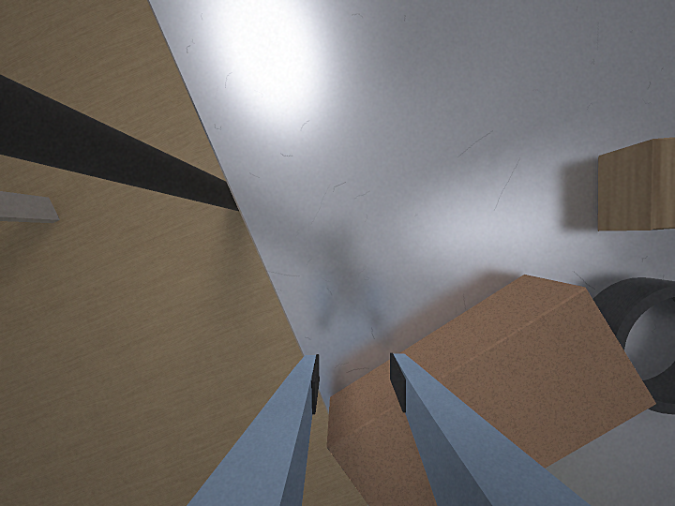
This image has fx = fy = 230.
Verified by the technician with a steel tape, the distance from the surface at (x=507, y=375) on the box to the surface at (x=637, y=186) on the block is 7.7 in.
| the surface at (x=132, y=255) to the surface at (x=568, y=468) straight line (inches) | 67.1 |
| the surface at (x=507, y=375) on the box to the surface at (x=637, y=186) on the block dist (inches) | 7.7 |
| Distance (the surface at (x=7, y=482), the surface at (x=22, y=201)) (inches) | 66.1 |
